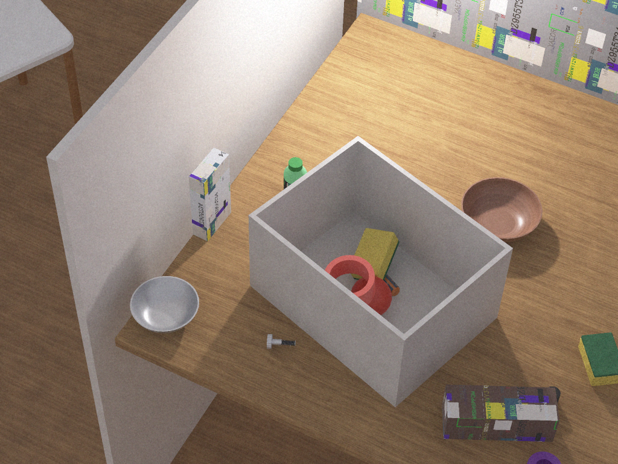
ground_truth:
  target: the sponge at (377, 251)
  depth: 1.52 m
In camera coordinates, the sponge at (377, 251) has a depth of 1.52 m.
